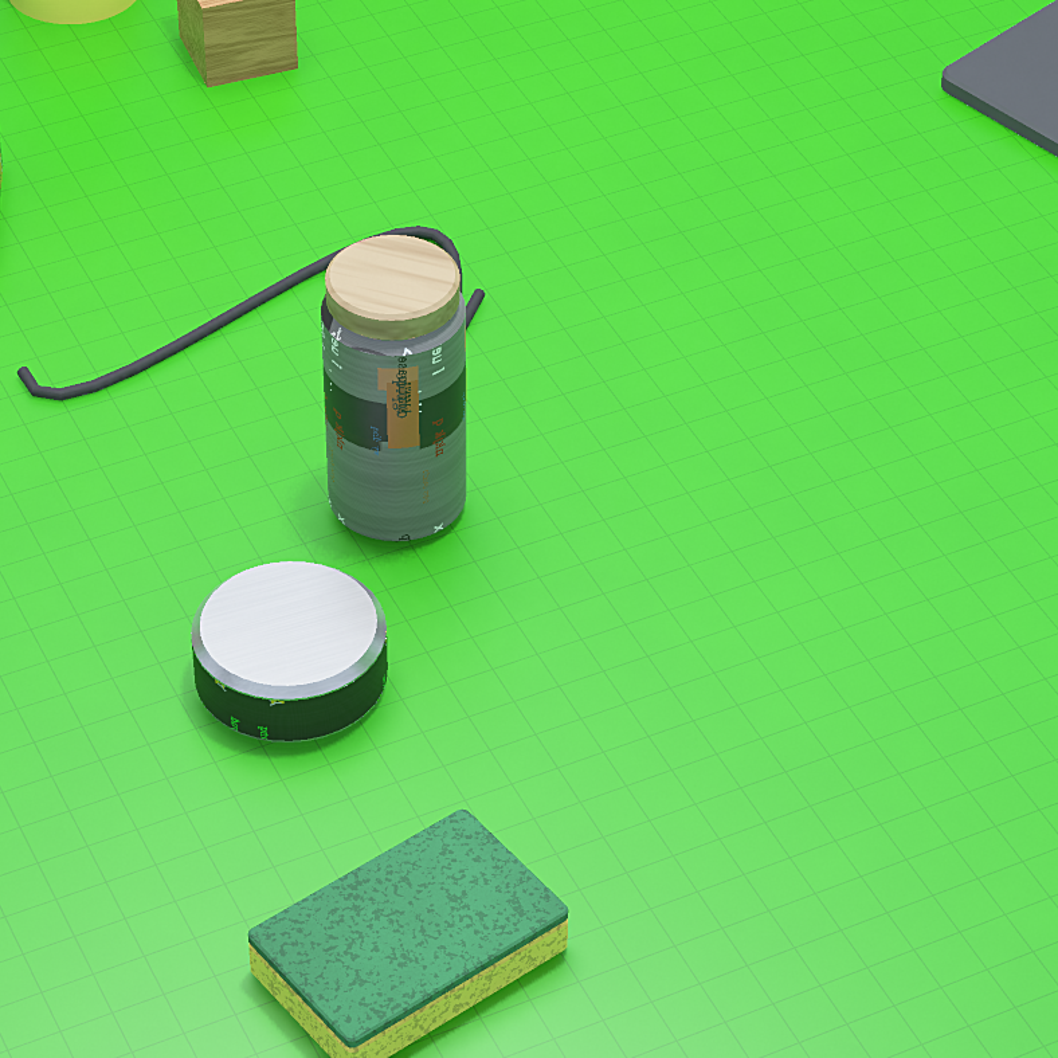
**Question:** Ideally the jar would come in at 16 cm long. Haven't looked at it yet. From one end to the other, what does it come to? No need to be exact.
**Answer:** 14 cm.

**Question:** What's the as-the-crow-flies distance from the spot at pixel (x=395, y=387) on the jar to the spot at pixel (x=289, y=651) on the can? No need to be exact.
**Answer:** 13 cm.

